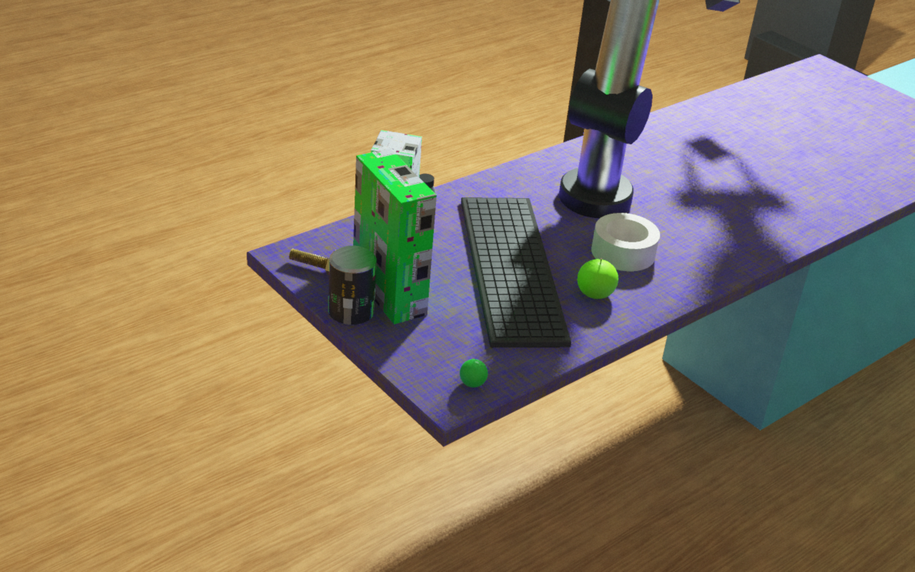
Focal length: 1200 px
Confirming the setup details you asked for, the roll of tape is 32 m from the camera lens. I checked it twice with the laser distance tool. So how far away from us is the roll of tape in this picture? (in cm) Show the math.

32 m can't be right, so I'll go by the picture.
Physical span ≈ 11.2 cm
Edge pixels: (593, 235), (656, 248)
Span in pixels = √((656 − 593)² + (248 − 235)²) = 64 px
Depth = focal length × physical span ÷ span in pixels = 1200 × 11.2 ÷ 64 = 210.0 cm
